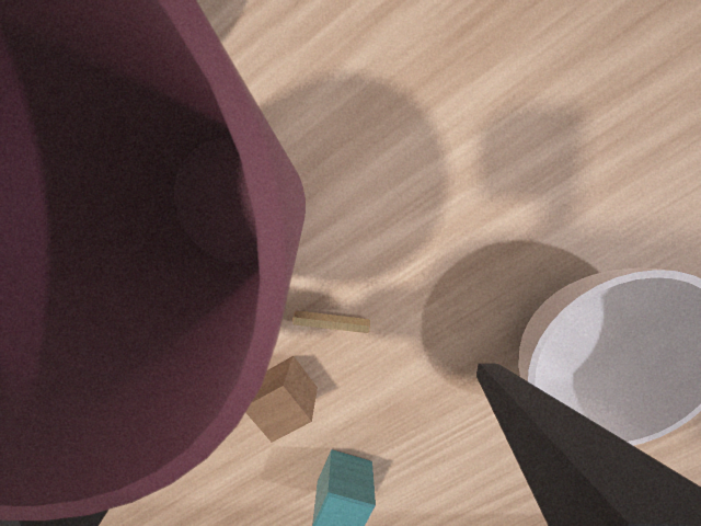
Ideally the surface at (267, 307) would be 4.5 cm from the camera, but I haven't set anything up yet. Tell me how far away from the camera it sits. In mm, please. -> 34
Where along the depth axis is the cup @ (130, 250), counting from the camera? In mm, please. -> 99
